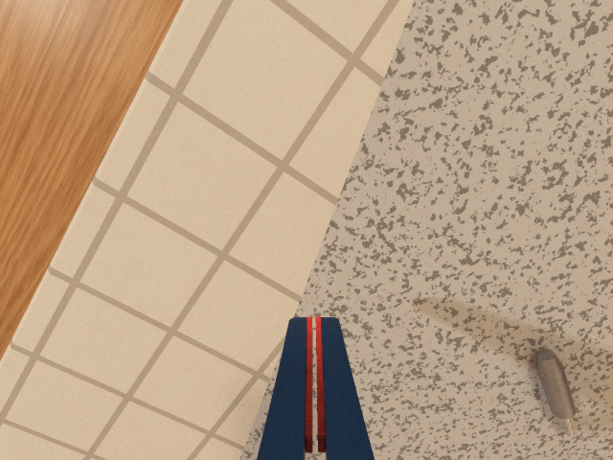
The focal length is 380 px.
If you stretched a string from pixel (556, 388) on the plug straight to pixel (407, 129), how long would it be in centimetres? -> roughly 14 cm
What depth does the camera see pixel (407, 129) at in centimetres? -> roughly 14 cm
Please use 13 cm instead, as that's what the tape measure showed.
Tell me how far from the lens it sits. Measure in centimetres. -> 13 cm
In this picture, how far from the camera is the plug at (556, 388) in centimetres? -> roughly 16 cm
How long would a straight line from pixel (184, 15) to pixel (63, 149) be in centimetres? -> roughly 70 cm
